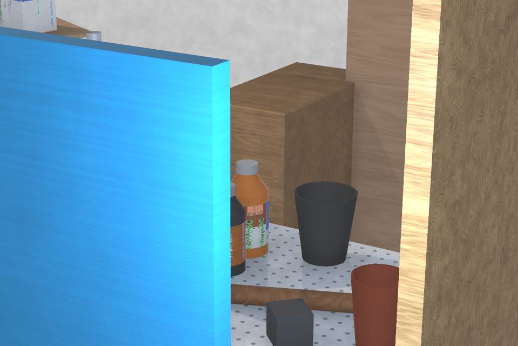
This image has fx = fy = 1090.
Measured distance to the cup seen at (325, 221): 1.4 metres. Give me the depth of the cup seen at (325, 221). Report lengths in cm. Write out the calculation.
Depth = 140.0 cm (given)
No estimate is needed, so the answer is 140.0 cm.
